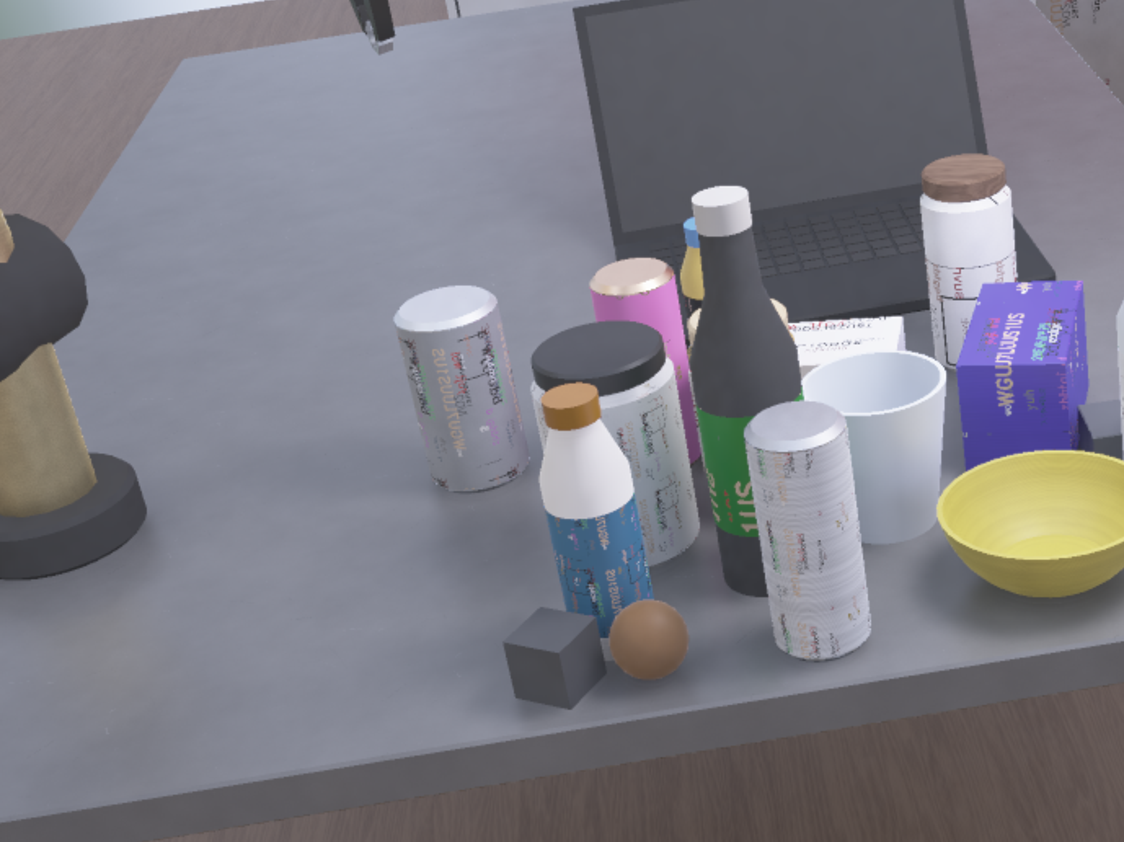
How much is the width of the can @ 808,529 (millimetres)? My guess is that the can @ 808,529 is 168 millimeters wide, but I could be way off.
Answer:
52 millimeters.
